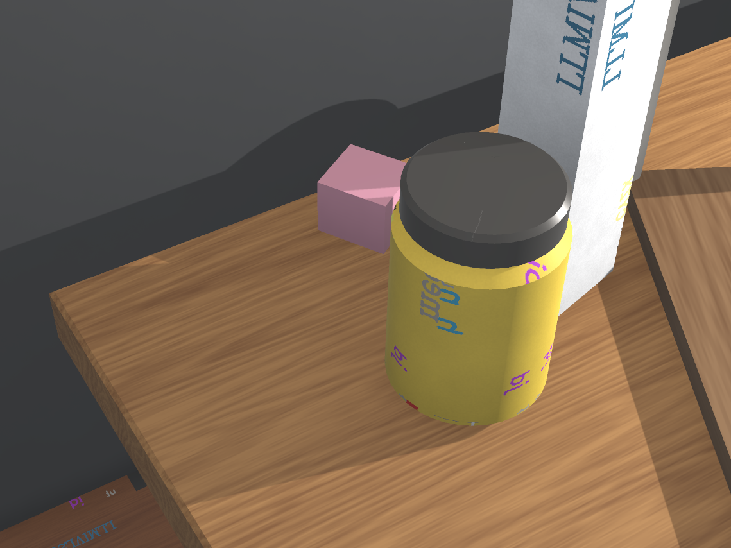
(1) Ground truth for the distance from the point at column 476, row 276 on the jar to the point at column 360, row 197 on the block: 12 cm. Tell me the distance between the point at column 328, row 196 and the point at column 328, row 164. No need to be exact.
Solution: 57 cm.
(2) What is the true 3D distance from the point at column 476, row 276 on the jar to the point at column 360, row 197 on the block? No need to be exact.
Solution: 12 cm.
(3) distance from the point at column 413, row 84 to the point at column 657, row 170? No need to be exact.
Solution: 54 cm.
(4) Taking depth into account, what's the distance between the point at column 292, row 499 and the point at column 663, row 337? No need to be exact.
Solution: 17 cm.
